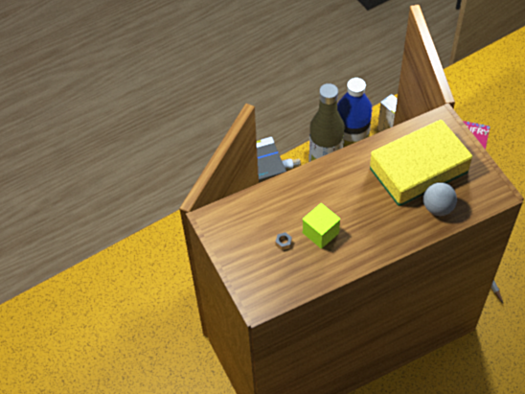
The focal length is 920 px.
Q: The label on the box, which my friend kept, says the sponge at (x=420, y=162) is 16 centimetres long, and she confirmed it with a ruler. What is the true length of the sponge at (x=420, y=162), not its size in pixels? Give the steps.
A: Actual span = 16.0 cm (from the question)
No estimate is needed, so the answer is 16.0 cm.
